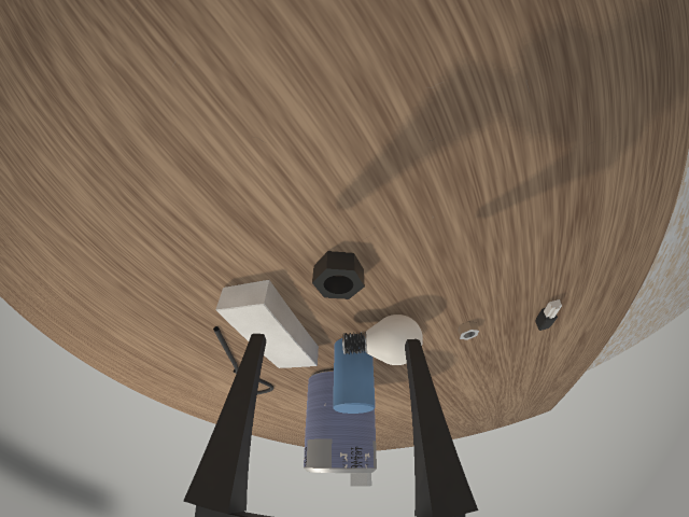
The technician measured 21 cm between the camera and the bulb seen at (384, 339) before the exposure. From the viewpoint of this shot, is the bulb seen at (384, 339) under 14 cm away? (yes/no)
no
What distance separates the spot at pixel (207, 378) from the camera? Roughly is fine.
39 cm
